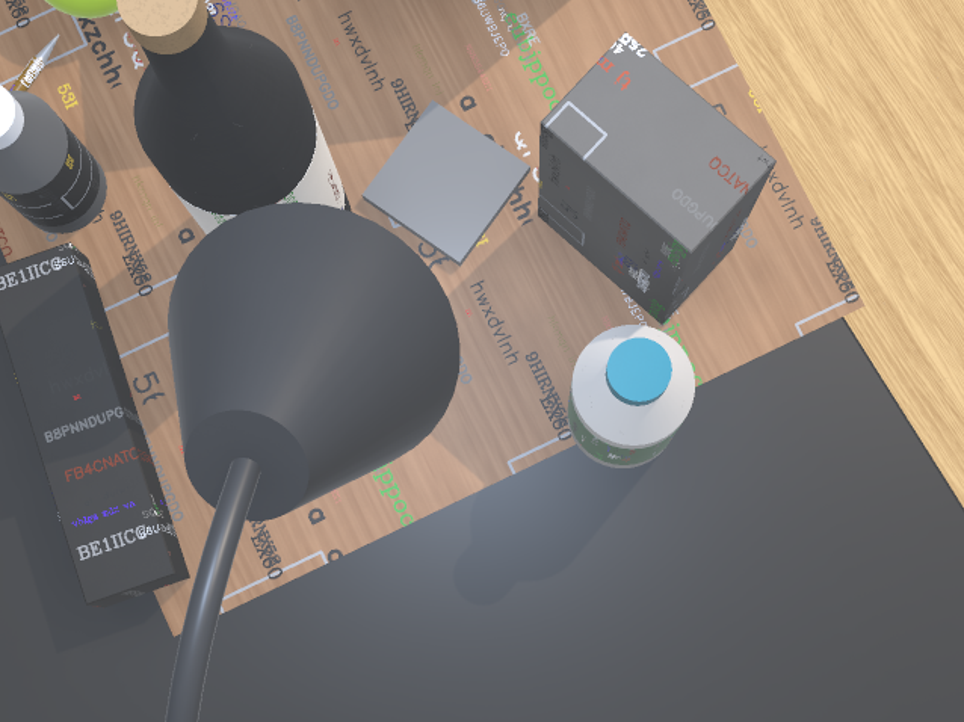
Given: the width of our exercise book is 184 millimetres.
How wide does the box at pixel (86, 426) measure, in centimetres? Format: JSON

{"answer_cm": 5.3}

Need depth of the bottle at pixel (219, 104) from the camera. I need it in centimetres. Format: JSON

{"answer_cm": 62.9}

